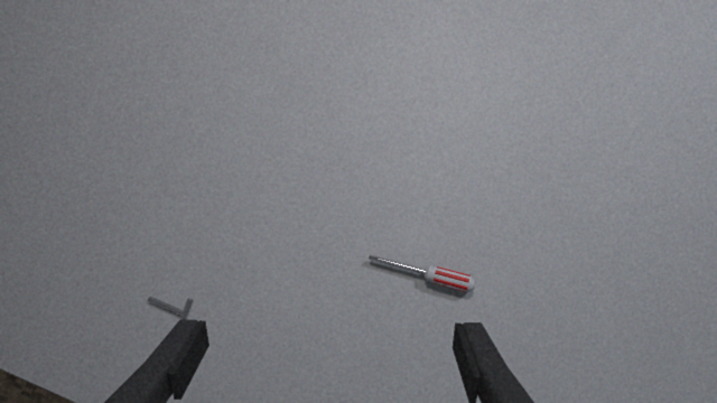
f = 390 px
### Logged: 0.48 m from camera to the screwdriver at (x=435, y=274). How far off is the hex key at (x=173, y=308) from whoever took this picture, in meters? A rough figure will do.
around 0.57 m

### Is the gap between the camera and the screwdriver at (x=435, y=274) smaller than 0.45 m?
no

